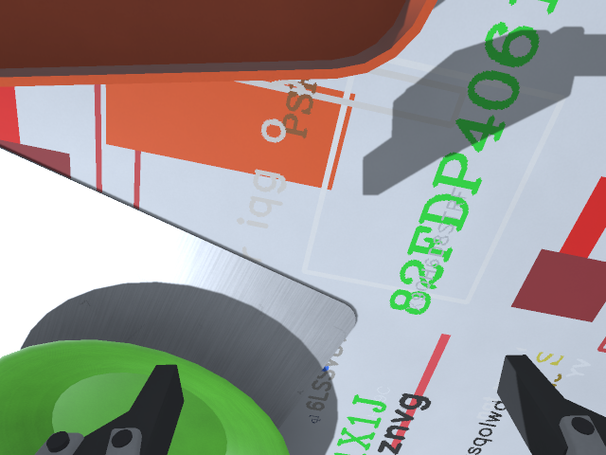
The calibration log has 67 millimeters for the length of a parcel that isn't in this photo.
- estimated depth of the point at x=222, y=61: 140 millimeters.
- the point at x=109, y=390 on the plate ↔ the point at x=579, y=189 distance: 232 millimeters.
